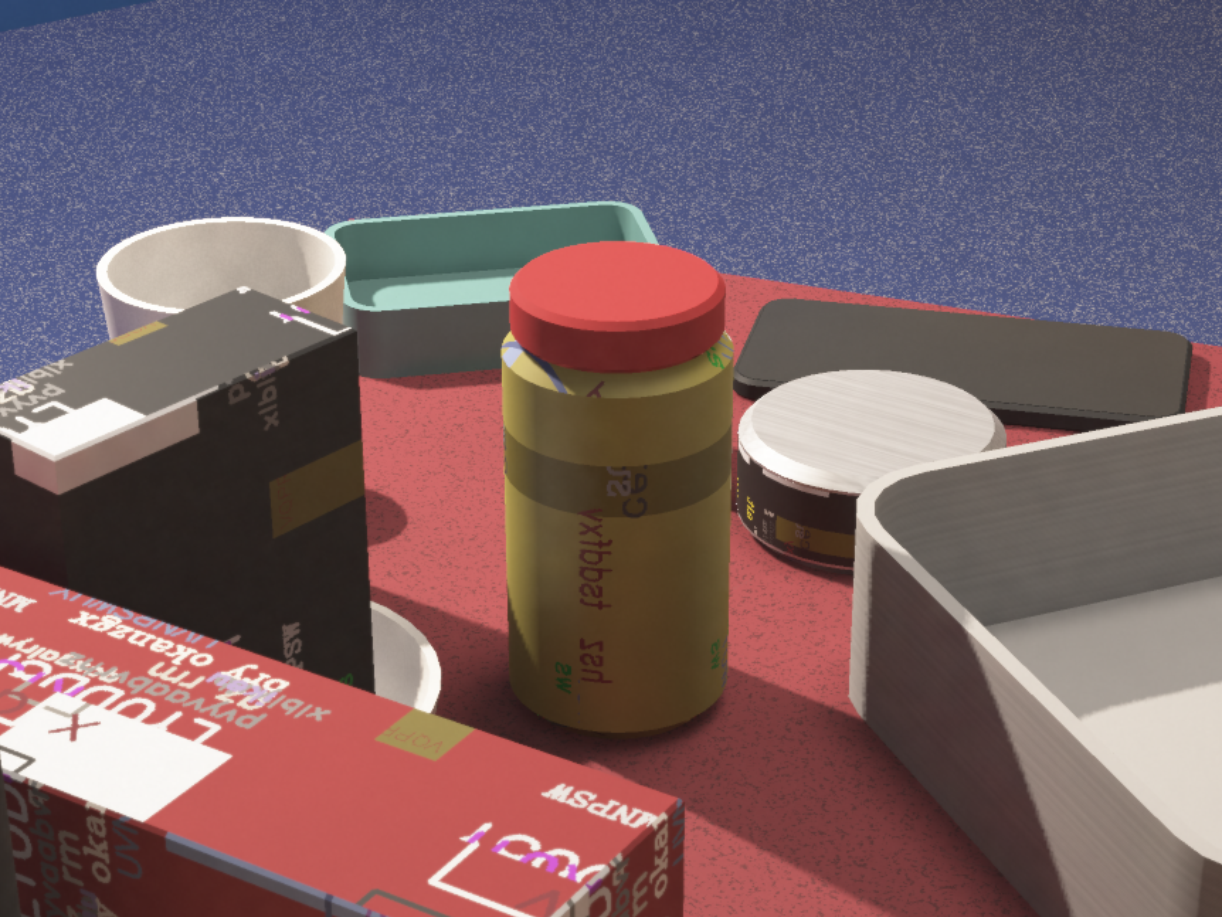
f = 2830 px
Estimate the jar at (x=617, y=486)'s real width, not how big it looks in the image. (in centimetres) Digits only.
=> 6.2
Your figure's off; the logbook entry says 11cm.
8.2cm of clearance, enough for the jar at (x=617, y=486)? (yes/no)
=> no
